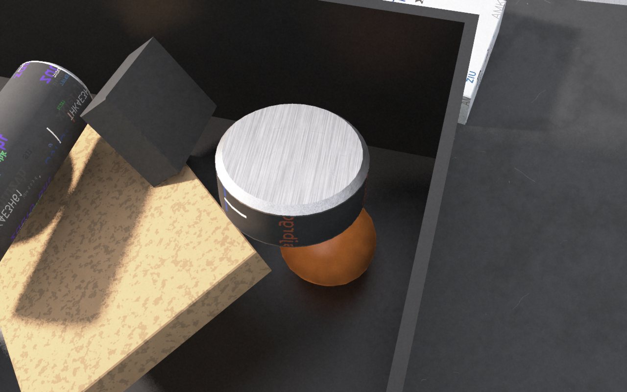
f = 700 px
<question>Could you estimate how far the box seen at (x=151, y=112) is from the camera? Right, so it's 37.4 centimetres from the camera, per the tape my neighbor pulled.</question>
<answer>37.4 centimetres</answer>
